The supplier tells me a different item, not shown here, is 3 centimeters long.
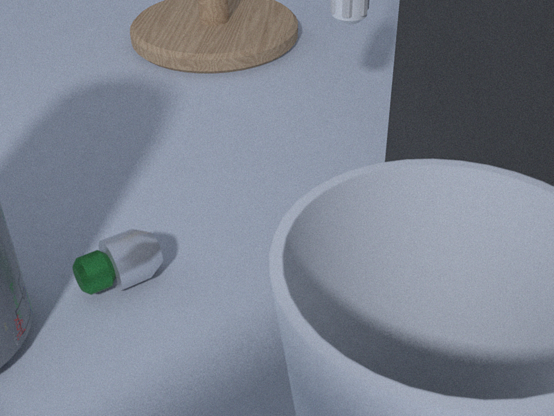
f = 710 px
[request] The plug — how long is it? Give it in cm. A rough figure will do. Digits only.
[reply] 4
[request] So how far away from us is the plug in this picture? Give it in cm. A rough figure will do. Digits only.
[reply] 29
